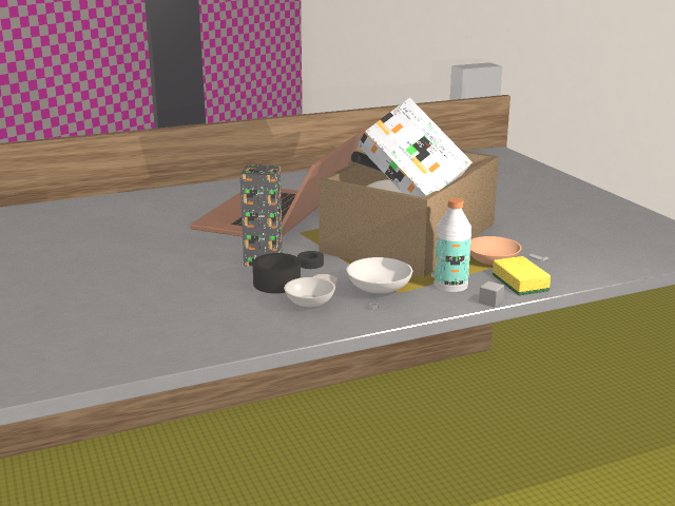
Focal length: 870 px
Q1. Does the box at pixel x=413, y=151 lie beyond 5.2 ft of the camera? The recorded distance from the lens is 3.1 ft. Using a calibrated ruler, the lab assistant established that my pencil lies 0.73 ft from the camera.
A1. no

